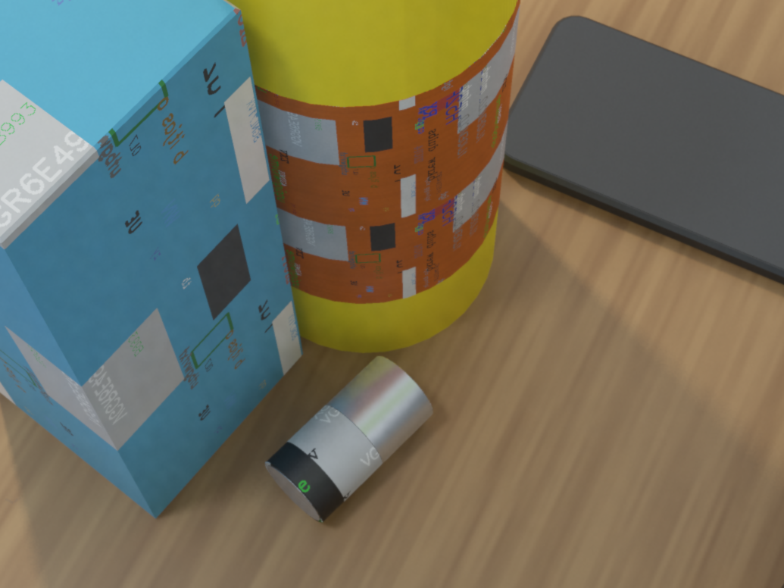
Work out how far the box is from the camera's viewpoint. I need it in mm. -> It's roughly 329 mm from the lens.
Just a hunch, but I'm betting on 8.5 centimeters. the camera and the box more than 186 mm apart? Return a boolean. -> True
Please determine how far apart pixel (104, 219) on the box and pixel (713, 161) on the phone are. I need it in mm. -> About 261 mm, straight-line.
